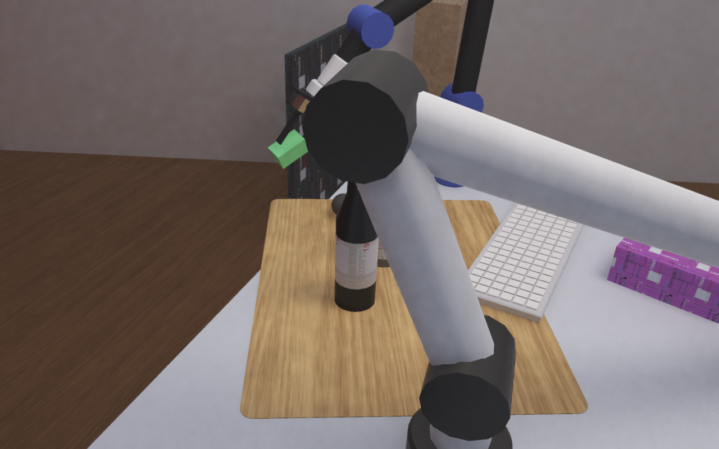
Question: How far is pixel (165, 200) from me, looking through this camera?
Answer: 3144mm.

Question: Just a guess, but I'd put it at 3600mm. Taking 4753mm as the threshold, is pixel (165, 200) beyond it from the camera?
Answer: Nope.

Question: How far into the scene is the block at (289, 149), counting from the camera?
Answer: 1092mm.

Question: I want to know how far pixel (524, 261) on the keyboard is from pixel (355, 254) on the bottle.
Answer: 308mm.

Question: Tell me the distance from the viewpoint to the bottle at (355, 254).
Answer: 853mm.

